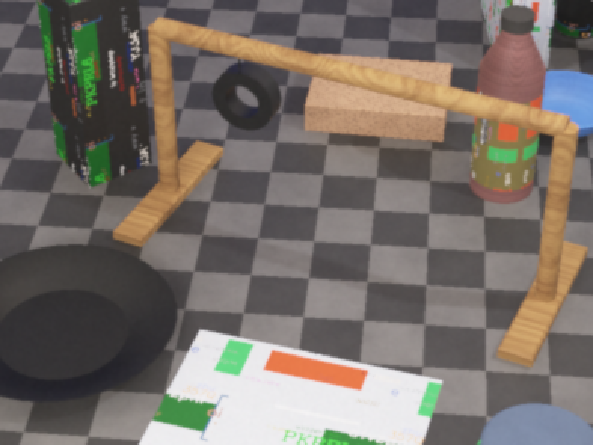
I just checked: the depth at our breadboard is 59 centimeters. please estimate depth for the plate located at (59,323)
122.9 centimeters
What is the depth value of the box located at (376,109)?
143.5 centimeters
